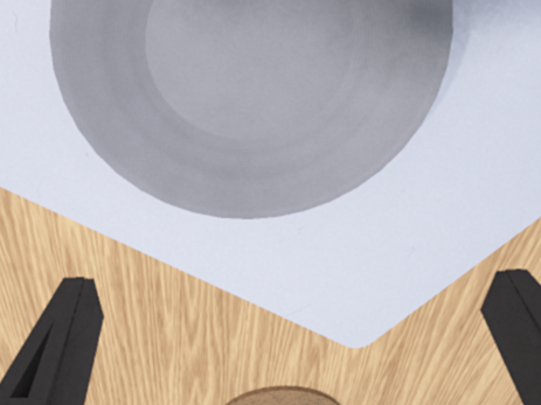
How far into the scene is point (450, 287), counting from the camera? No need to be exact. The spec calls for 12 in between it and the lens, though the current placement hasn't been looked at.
13 in
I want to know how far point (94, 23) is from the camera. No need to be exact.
8 in
